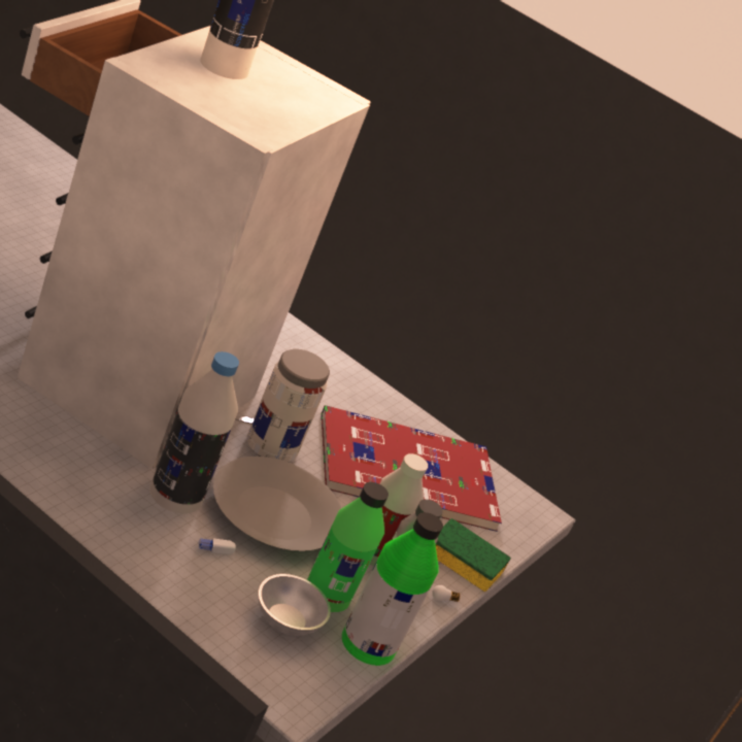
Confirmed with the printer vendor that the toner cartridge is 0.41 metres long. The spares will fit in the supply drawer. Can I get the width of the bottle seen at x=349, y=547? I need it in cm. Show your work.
Depth ~ 171.8 cm
Opposite edges: (328, 534), (372, 556)
Apparent size = sqrt((372 - 328)**2 + (556 - 534)**2) = 49 px
Focal length ~ 1500 px
Actual size = depth * apparent size / focal length = 171.8 * 49 / 1500 = 5.6 cm
